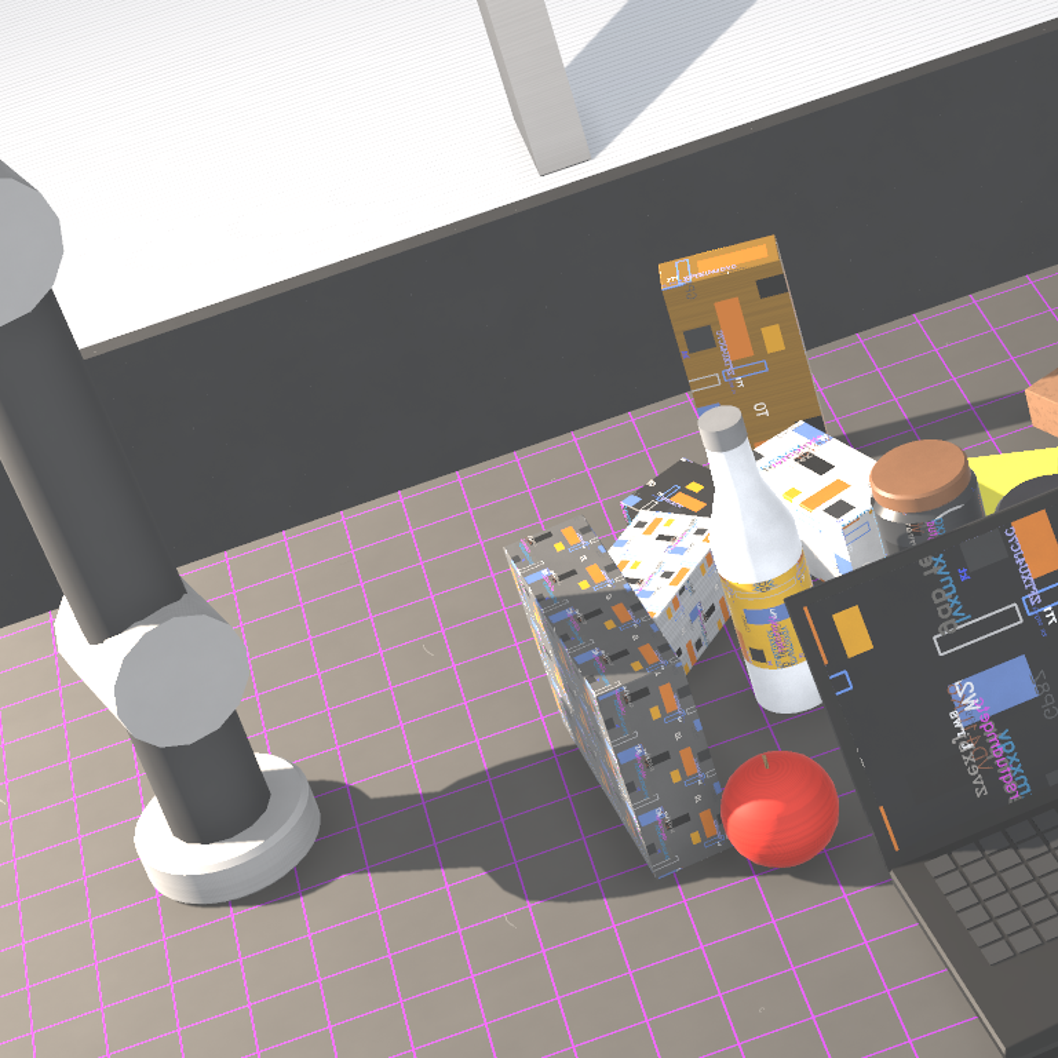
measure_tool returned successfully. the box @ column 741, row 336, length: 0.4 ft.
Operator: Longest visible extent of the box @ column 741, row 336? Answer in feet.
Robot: 0.4 ft, going by the figure you gave.
